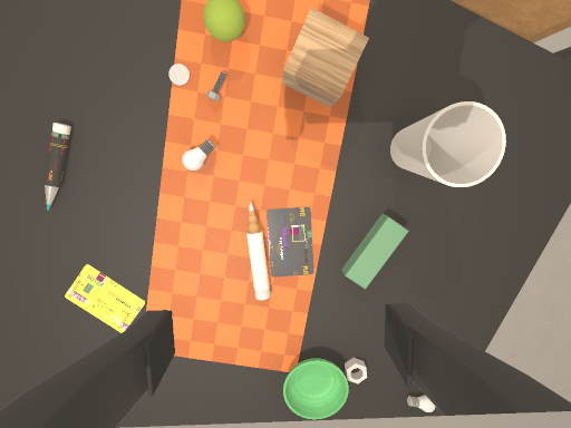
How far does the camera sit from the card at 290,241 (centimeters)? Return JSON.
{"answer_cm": 41.1}
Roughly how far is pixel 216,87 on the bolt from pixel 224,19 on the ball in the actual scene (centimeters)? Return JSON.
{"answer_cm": 6.8}
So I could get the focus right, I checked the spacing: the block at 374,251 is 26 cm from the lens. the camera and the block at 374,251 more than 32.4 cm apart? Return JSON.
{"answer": false}
